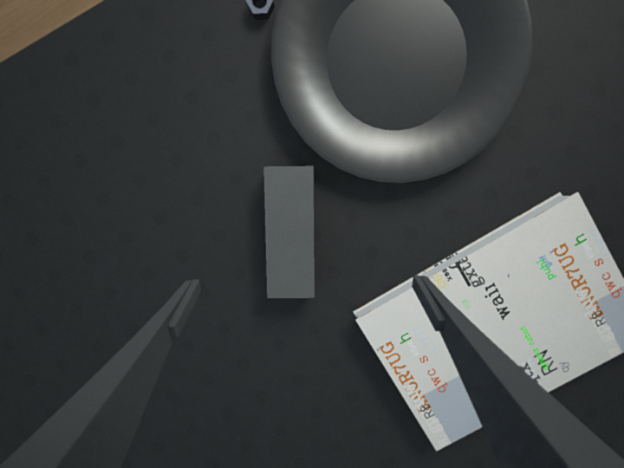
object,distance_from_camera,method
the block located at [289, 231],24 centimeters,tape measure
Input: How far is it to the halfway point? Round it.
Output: 12 centimeters
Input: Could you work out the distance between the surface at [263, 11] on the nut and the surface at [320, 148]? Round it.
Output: 11 centimeters
